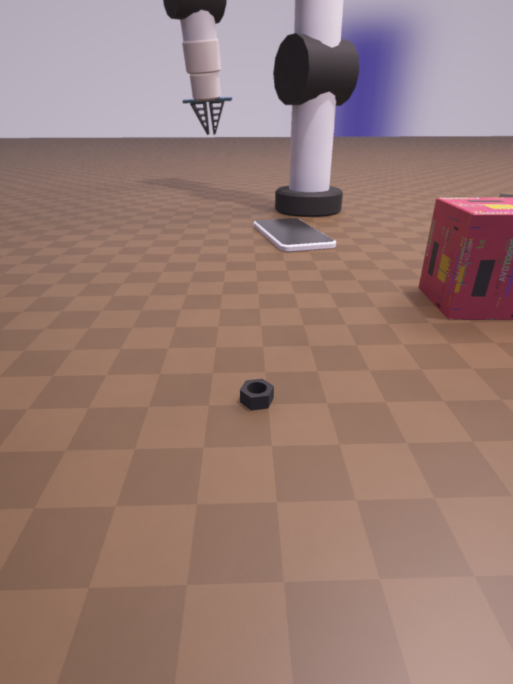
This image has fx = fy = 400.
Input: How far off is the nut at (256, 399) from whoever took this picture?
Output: 20.7 cm
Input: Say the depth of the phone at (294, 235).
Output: 50.2 cm
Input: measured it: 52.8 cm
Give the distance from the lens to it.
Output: 52.8 cm
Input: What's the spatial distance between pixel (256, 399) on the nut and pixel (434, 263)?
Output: 22.2 cm
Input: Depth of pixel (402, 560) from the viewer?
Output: 14.5 cm
